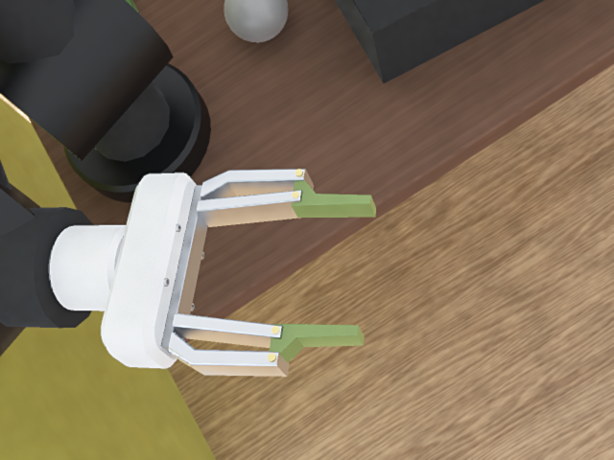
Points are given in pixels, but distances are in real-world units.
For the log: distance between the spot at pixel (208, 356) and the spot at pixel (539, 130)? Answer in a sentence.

They're about 1.09m apart.

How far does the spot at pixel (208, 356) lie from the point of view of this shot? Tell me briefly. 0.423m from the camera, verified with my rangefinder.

0.423m, going by the figure you gave.

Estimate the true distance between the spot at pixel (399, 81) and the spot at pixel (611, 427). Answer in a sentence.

It comes to 0.782m.

